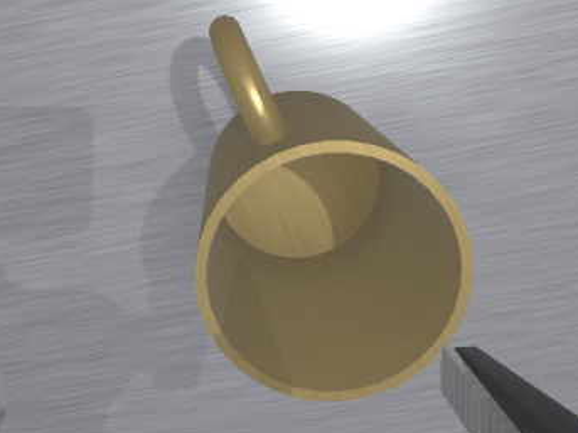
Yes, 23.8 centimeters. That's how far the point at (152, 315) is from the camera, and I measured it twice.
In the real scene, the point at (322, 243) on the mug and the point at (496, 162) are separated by 6.5 centimeters, point to point.
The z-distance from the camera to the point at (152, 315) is 23.8 centimeters.
